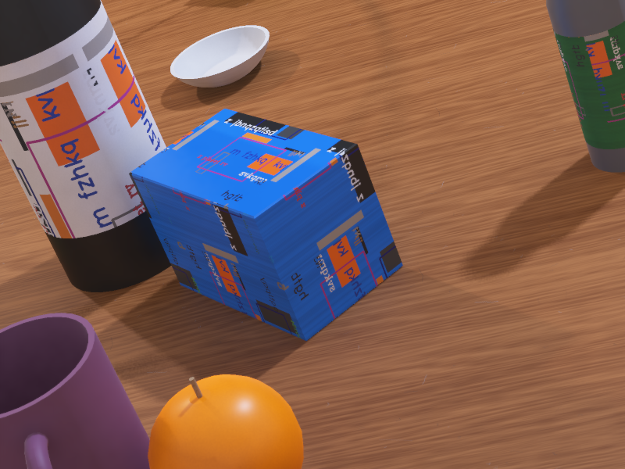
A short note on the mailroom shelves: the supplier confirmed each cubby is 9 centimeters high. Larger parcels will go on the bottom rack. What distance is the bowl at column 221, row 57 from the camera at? The bowl at column 221, row 57 sits about 115.5 centimeters away.
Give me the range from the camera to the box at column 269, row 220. Somewhere near 76.9 centimeters.
